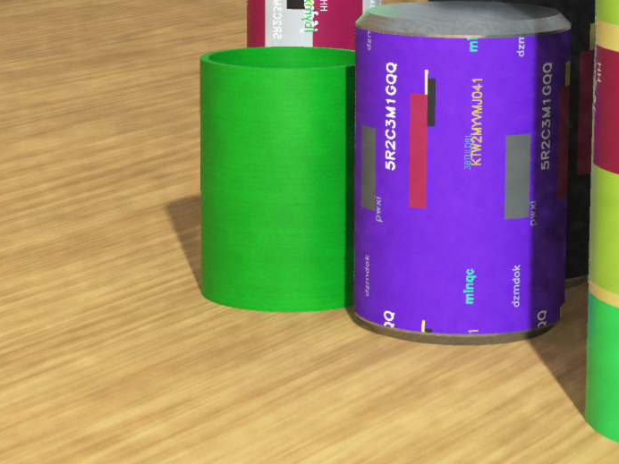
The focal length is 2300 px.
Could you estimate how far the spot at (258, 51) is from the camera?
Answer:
34.1 inches
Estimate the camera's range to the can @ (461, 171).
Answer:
30 inches
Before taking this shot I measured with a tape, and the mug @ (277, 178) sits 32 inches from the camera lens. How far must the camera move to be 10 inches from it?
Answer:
22 inches
